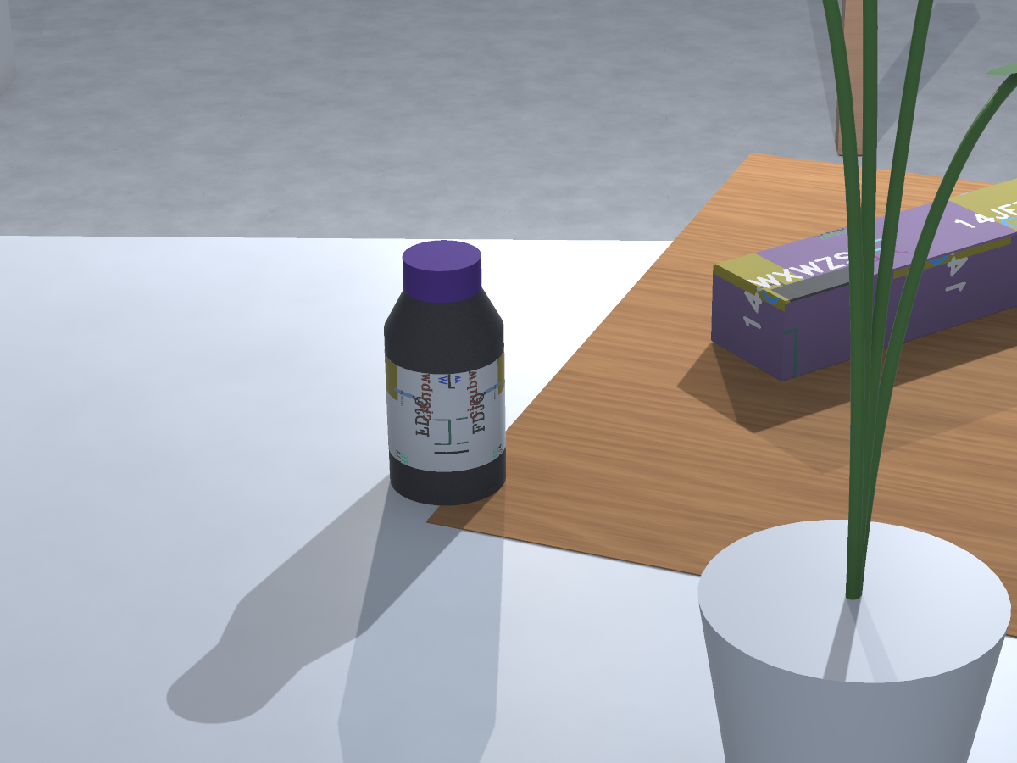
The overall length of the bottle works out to 103mm.
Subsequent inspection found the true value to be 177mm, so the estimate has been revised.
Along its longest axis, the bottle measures 177mm.
